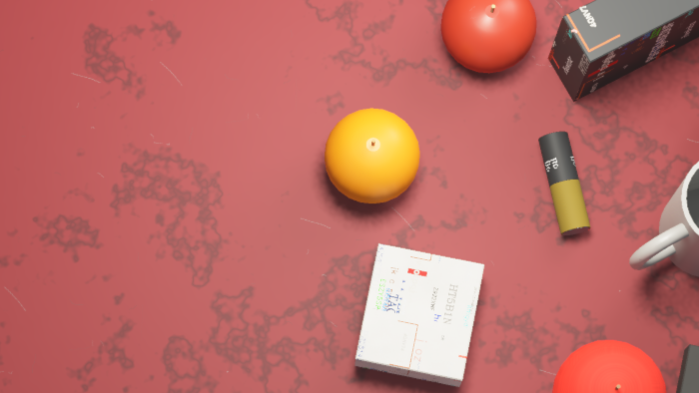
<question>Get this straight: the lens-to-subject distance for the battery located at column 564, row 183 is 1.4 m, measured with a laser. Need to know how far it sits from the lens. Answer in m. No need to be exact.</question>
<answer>No need to estimate: it's 1.4 m.</answer>
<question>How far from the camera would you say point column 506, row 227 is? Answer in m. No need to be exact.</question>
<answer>1.4 m from the camera.</answer>
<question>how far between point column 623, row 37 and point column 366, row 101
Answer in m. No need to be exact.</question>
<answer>0.2 m</answer>
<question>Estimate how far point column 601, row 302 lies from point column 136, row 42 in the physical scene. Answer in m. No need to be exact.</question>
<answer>I get 0.4 m.</answer>
